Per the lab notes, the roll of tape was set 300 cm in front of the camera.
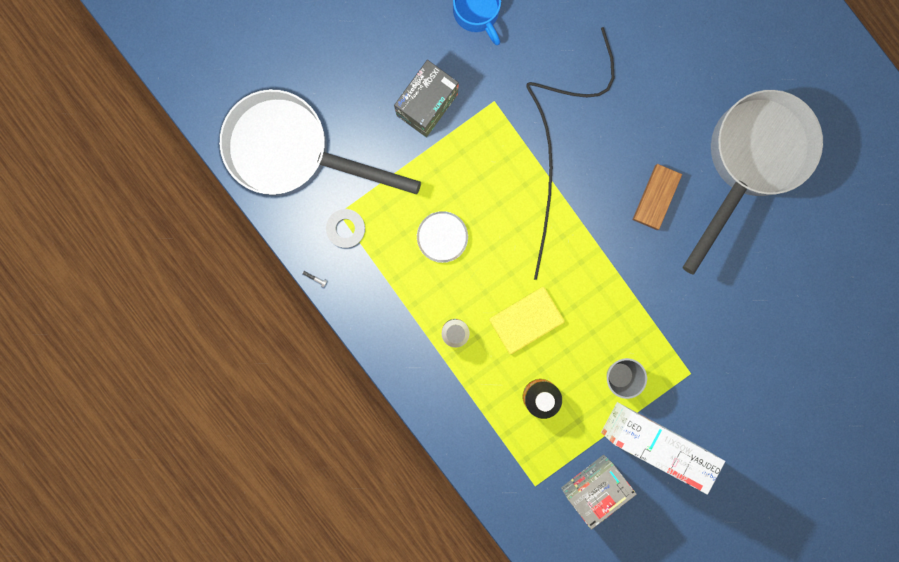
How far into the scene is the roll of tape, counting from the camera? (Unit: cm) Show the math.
Depth ≈ 300.0 cm (your figure)
Answer: 300.0 cm
